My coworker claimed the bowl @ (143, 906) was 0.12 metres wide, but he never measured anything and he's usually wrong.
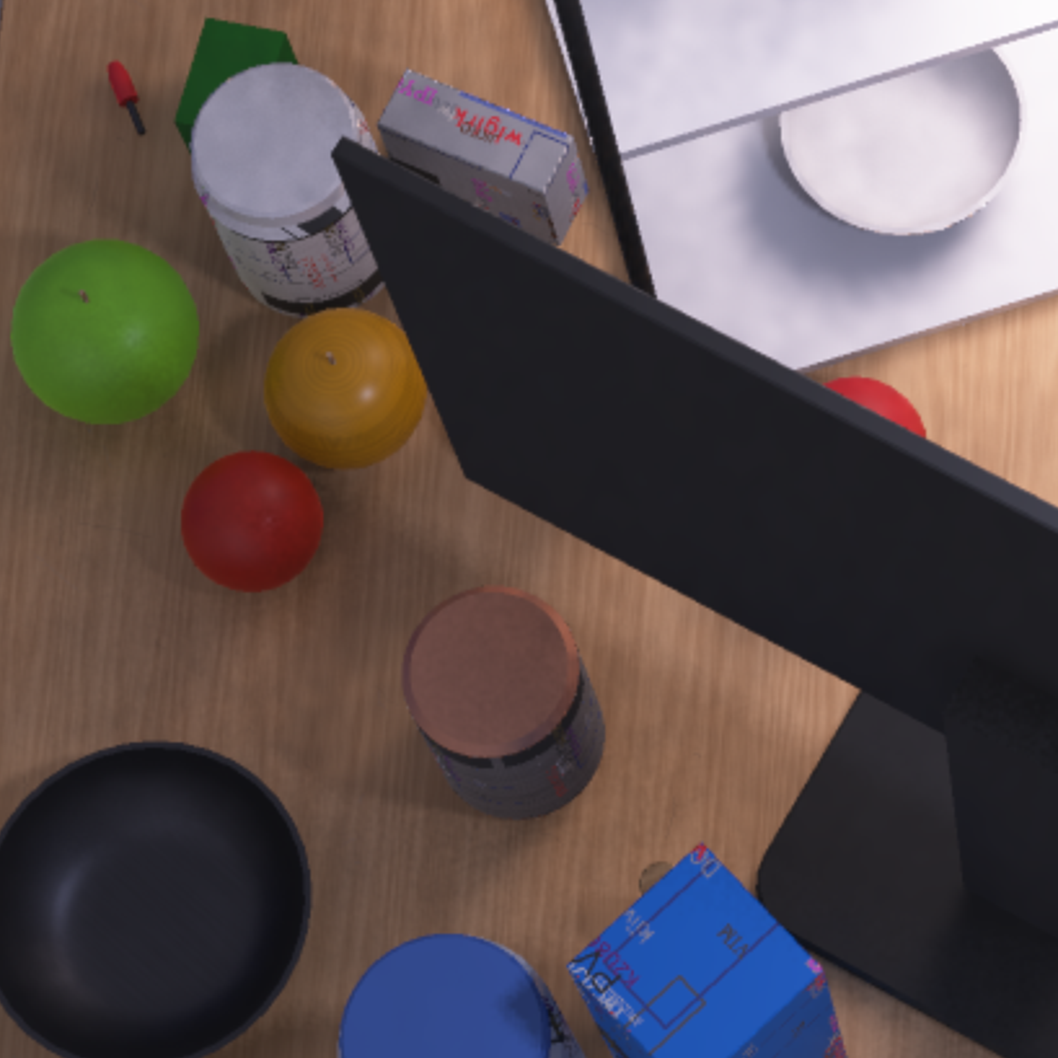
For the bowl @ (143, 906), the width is 0.14 metres.
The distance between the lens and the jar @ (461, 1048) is 1.7 metres.
